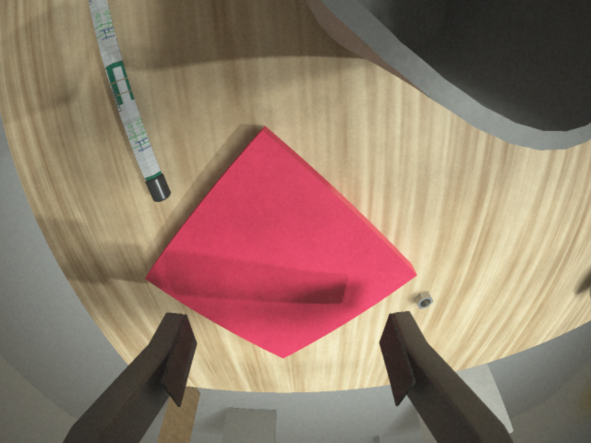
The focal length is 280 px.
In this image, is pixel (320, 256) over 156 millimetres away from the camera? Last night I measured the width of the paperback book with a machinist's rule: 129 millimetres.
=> No.
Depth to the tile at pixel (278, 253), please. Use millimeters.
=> Approximately 122 millimetres.
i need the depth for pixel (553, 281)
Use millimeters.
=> Approximately 154 millimetres.
